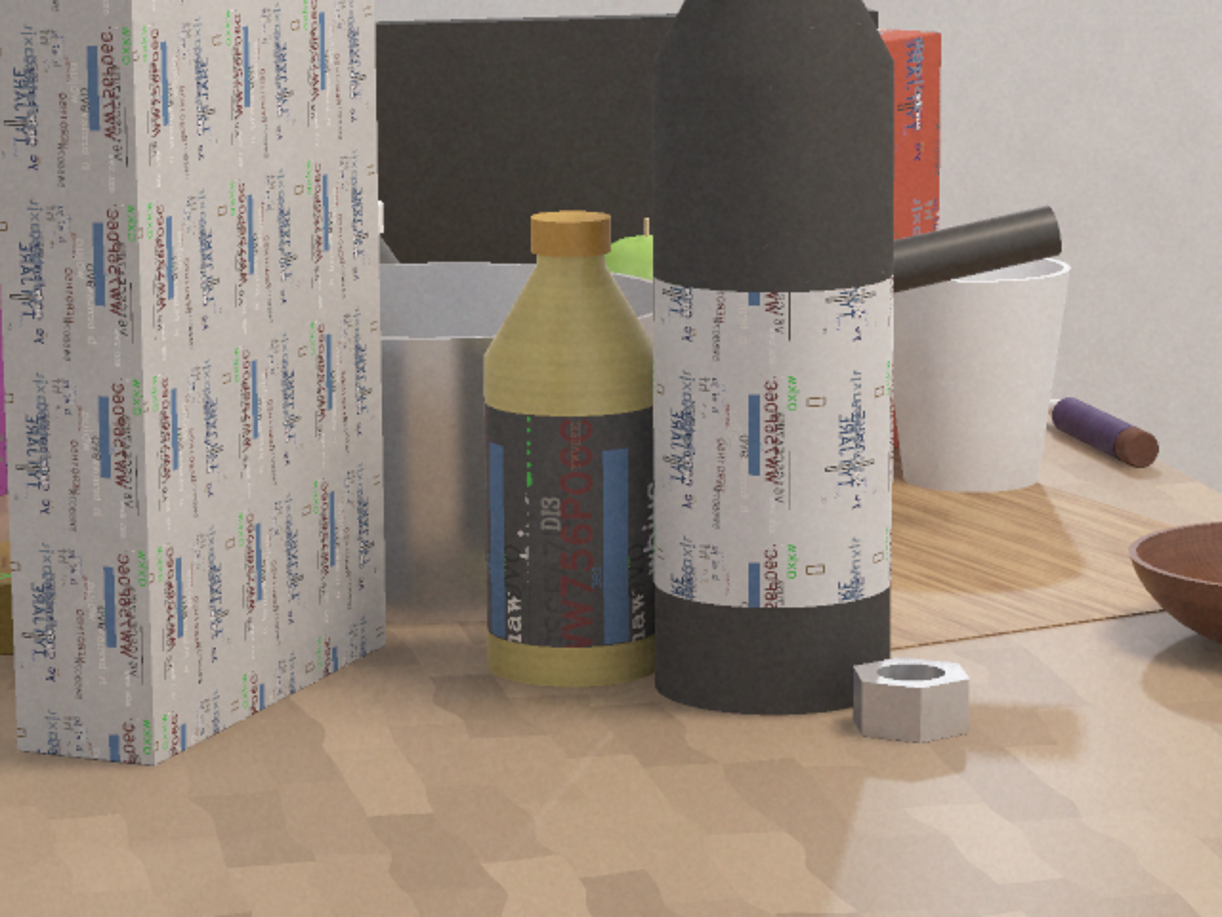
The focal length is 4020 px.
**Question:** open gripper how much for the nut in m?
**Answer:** Around 0.04 metres, I'd say.

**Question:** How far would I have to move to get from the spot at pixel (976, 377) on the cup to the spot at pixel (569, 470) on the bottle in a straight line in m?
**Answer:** I'd say 0.39 metres.

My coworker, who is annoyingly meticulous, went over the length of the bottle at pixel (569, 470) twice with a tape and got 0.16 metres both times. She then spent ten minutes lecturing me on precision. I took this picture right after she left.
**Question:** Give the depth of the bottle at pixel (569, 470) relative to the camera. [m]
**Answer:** Depth: 1.35 metres.

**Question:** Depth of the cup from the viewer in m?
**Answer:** It's 1.66 metres away.

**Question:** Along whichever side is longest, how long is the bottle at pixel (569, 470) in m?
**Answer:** 0.16 metres end to end.

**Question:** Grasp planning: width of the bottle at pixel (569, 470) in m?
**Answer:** 0.06 metres

